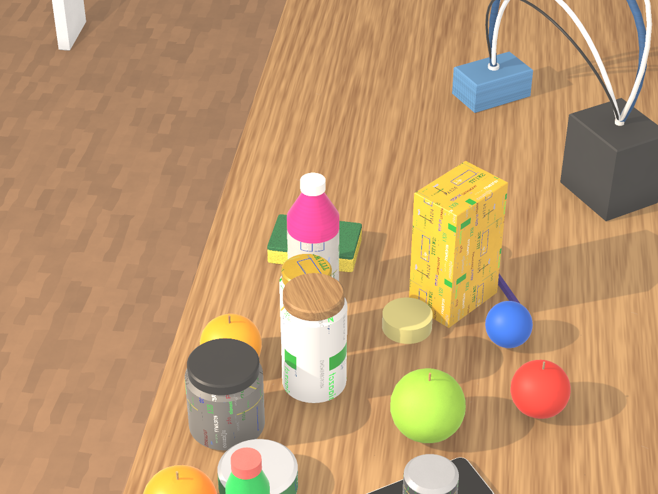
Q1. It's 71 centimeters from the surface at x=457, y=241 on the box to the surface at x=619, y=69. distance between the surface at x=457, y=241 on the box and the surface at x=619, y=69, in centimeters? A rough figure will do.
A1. 71 centimeters

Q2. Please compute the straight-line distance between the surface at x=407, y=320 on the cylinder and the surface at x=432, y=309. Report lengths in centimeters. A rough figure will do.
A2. 4 centimeters

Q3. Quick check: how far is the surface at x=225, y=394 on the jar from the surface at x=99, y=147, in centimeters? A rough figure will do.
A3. 204 centimeters

